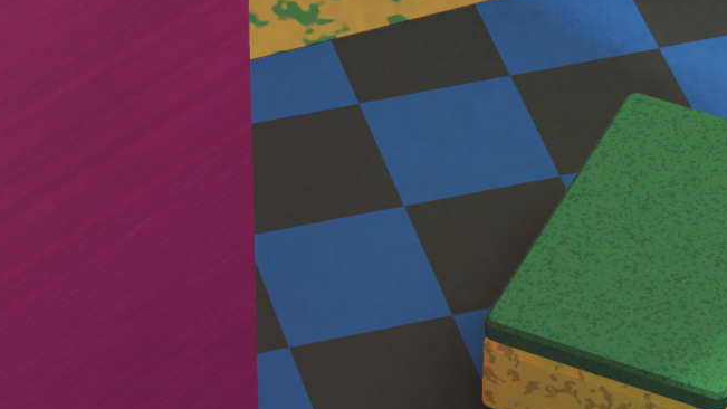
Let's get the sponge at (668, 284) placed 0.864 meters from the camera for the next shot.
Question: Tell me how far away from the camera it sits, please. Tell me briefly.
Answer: 0.791 meters or so.

